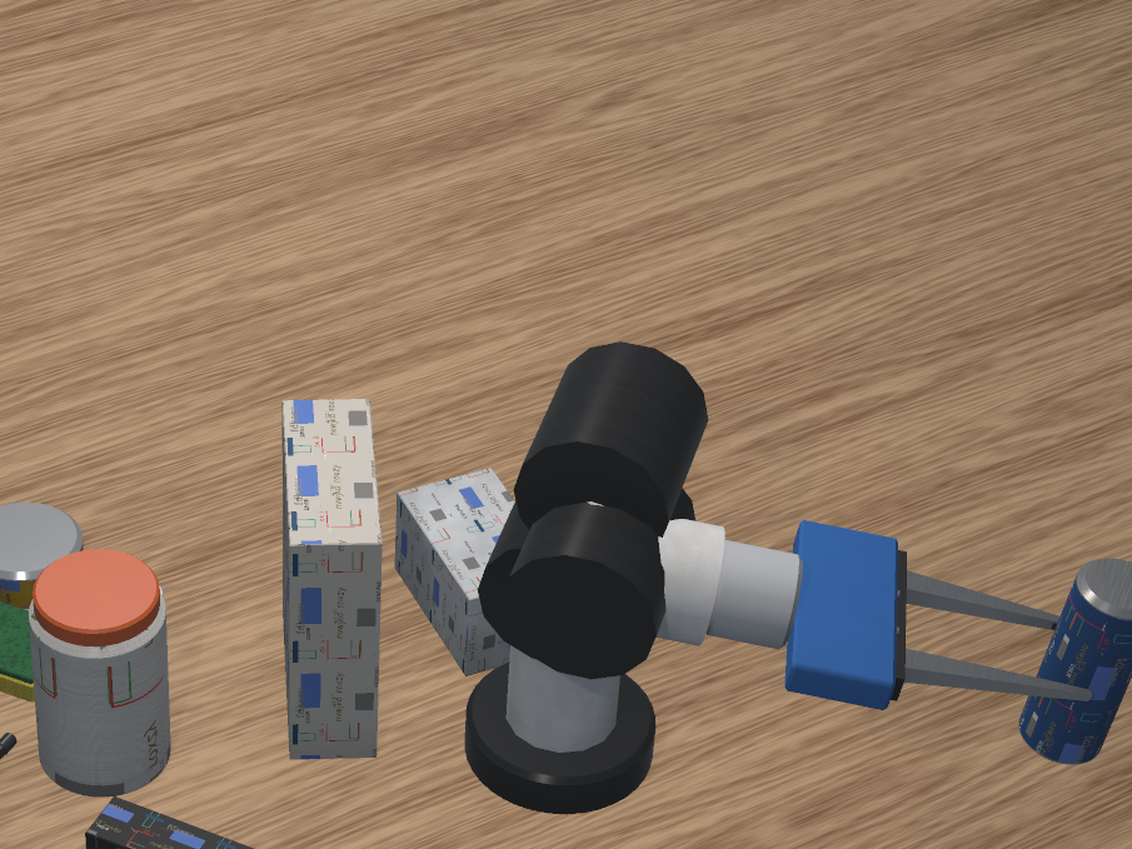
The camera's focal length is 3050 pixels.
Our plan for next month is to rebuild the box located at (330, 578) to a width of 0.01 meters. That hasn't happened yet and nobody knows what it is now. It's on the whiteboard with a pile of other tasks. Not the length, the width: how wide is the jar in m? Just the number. 0.09
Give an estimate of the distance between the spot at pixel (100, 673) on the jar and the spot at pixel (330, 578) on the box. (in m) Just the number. 0.16
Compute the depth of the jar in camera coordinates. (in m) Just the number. 1.95
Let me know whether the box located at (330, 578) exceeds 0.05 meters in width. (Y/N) Y
